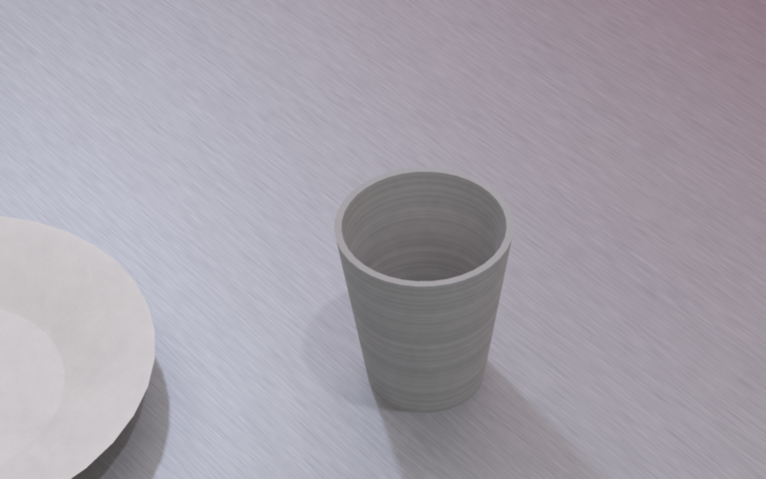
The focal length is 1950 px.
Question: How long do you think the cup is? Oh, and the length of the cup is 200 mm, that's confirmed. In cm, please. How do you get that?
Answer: Actual size = 20.0 cm (your figure)
So the length is 20.0 cm.
